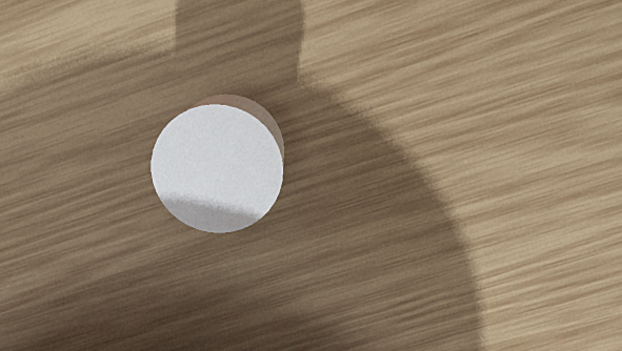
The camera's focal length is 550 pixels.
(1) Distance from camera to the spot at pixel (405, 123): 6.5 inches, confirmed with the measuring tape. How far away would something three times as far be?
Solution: 19.5 inches
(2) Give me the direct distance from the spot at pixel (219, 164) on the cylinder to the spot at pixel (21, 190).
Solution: 2.8 inches
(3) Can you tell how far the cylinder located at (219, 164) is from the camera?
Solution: 5.5 inches
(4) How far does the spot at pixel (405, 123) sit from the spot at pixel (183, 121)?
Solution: 2.6 inches
